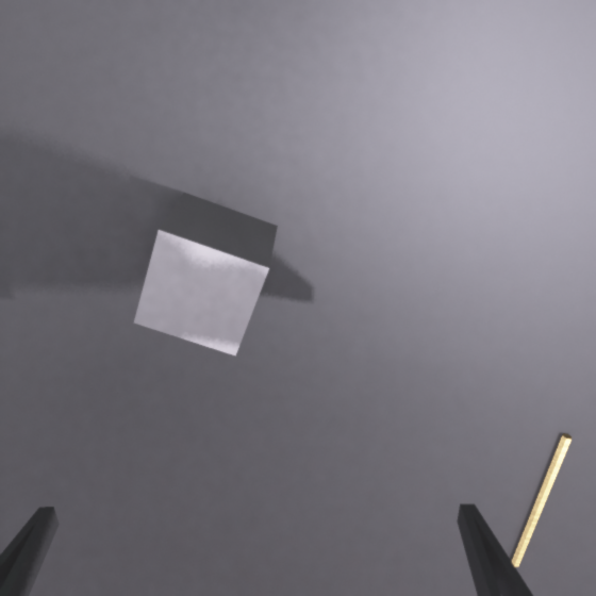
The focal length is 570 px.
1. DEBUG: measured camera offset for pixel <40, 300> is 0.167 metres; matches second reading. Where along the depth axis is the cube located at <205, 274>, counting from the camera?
0.131 metres
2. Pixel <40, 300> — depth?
0.167 metres
